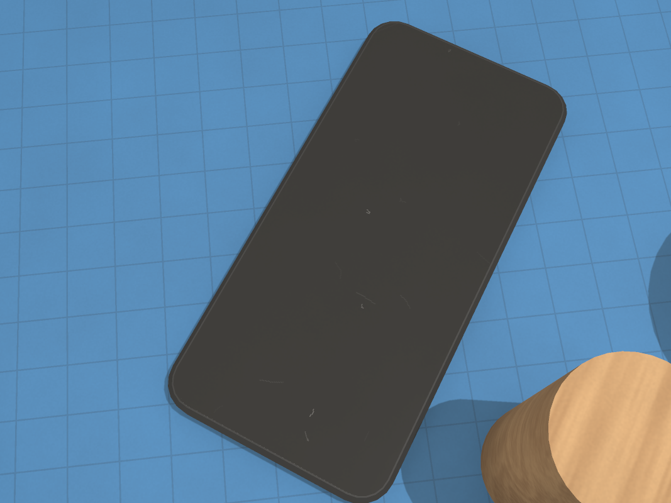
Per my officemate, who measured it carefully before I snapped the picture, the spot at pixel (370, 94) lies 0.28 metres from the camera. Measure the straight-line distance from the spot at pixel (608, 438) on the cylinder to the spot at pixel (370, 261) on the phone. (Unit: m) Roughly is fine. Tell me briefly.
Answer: Straight line: 0.11 metres.
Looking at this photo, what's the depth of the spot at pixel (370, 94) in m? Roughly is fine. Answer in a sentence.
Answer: The answer is 0.28 metres.
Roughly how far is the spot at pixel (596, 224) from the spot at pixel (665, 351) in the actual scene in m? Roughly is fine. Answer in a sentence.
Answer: I get 0.05 metres.
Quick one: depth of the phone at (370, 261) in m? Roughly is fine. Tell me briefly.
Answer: 0.26 metres from the camera.
